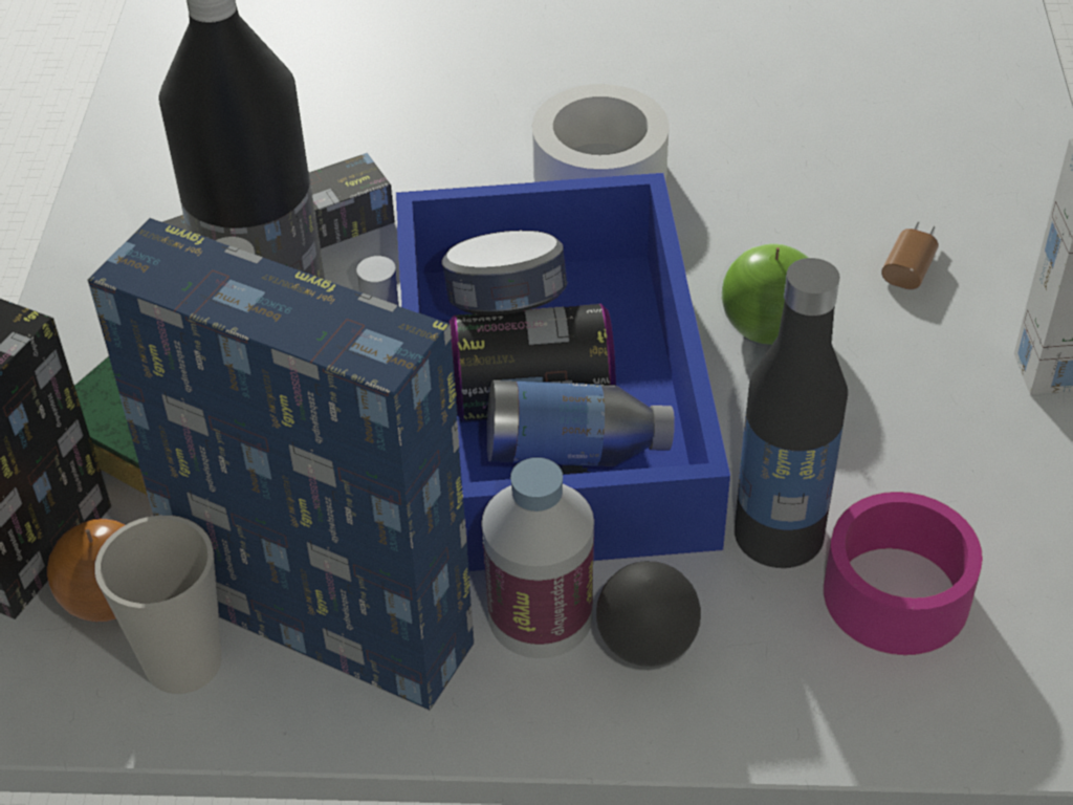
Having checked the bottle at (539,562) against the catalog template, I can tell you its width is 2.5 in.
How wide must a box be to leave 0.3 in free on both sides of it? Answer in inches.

3.1

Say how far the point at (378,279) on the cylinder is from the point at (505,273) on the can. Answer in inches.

5.2

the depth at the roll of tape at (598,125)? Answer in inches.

55.5

